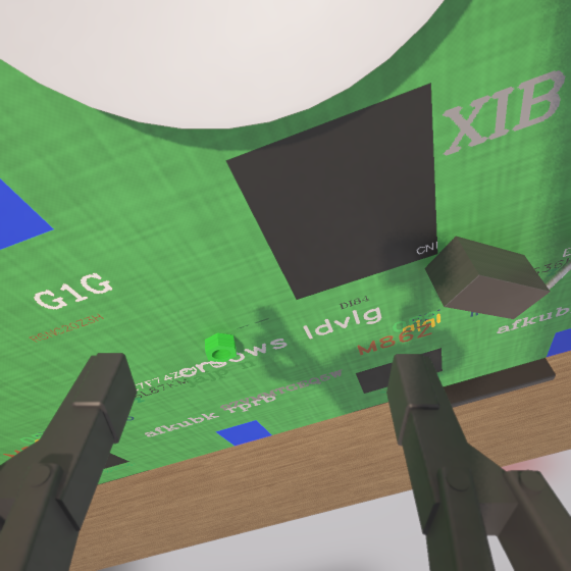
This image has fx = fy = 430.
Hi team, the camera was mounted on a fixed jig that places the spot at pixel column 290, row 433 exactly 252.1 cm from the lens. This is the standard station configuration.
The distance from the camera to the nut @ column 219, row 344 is 28 cm.
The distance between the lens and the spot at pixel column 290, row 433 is 252.1 cm.
